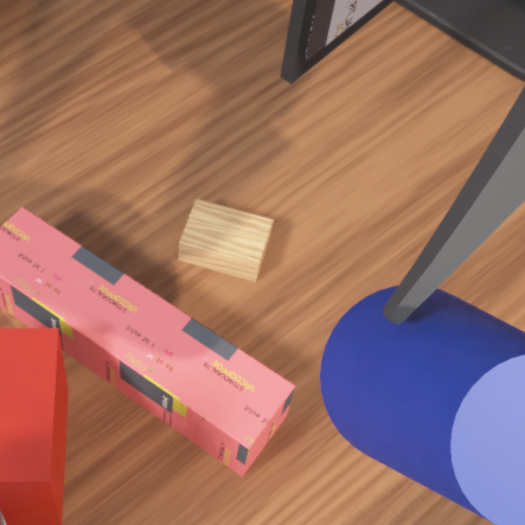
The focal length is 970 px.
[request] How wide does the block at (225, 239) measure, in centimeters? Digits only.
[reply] 4.8
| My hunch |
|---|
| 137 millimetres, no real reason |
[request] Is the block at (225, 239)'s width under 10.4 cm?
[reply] yes
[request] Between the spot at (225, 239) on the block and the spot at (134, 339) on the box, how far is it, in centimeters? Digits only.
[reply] 9.6
